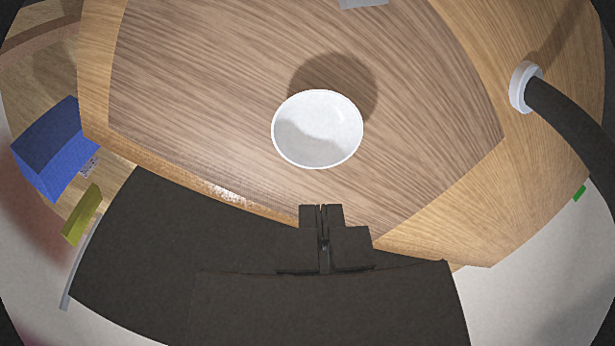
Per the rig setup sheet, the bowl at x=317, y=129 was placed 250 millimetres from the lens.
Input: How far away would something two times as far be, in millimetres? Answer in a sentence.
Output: That comes to 500 millimetres.
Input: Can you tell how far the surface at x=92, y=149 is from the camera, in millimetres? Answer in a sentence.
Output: The depth of the surface at x=92, y=149 is 923 millimetres.
